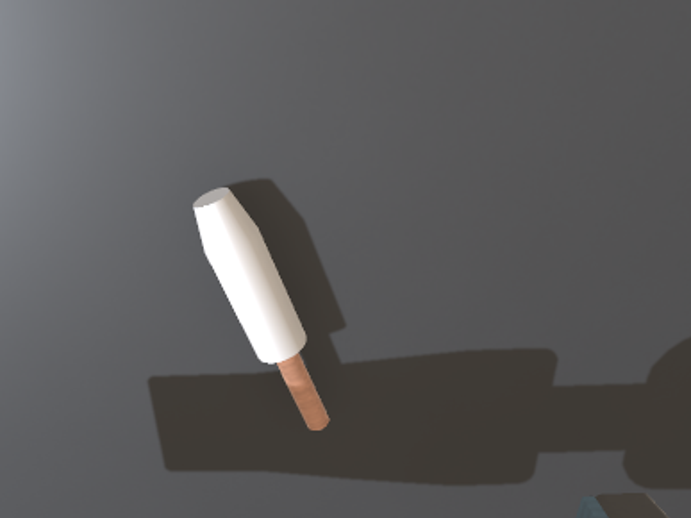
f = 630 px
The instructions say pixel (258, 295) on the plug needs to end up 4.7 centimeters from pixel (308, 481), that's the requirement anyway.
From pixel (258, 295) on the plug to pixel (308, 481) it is 4.8 centimeters.
